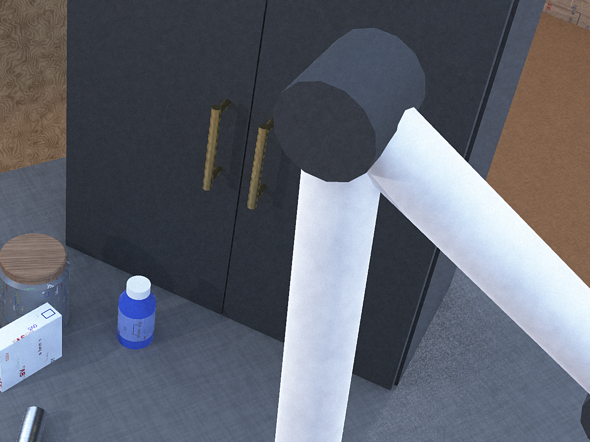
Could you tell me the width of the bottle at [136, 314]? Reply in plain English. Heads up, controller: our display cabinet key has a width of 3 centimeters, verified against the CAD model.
It's about 5 centimeters across.
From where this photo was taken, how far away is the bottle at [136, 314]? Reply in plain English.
The bottle at [136, 314] sits about 138 centimeters away.
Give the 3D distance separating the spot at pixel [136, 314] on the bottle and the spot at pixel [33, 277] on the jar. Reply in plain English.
They're about 14 centimeters apart.
